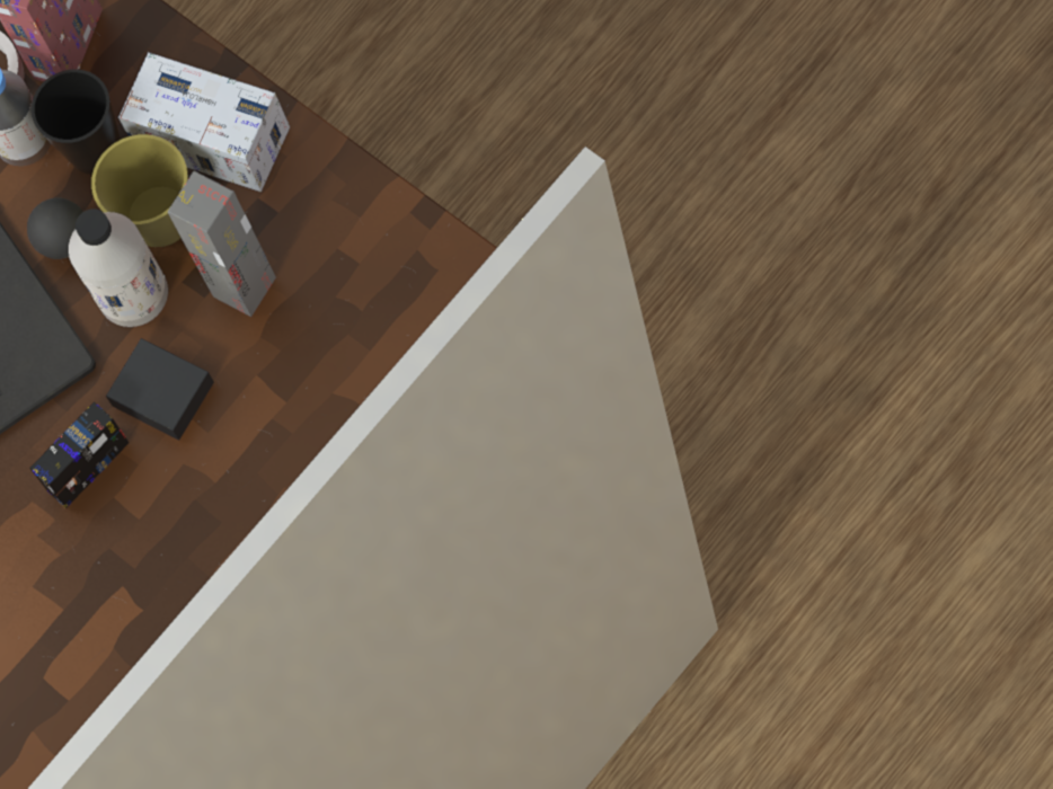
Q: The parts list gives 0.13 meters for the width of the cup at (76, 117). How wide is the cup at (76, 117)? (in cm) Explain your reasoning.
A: Physical size ~ 13.0 cm (as stated)
There's nothing to calculate: the width is 13.0 cm.
